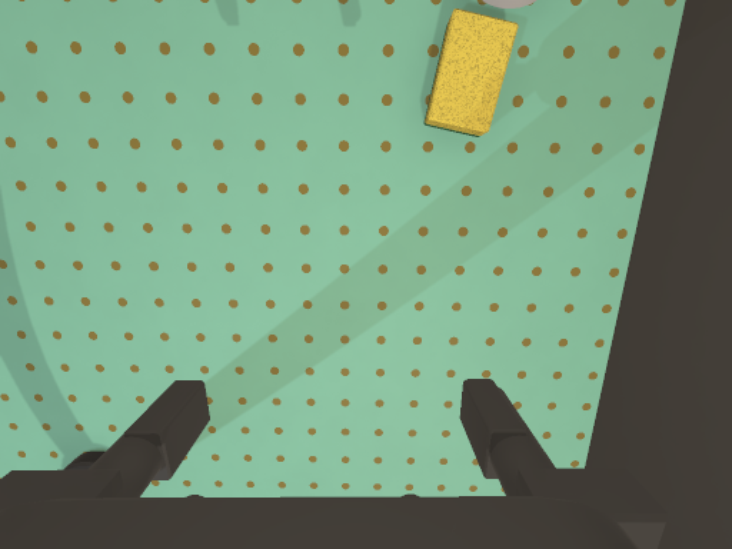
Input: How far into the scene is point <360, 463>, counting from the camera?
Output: 15.6 inches
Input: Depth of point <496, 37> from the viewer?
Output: 10.3 inches
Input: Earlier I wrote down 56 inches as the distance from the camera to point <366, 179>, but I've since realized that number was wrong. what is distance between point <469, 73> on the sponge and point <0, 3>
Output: 16.6 inches
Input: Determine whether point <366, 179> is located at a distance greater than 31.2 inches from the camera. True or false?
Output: false
